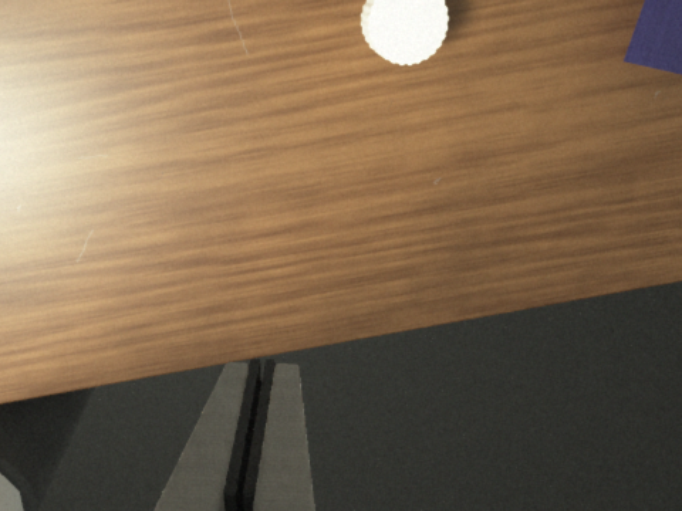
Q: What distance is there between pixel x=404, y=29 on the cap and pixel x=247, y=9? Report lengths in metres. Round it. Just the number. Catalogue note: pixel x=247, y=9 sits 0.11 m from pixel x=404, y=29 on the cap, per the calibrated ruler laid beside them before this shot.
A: 0.11
